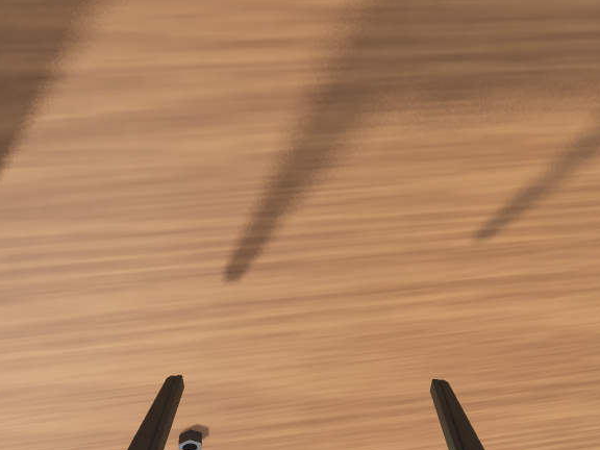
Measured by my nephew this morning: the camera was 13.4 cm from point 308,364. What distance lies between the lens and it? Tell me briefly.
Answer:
Using the given value, 13.4 cm.
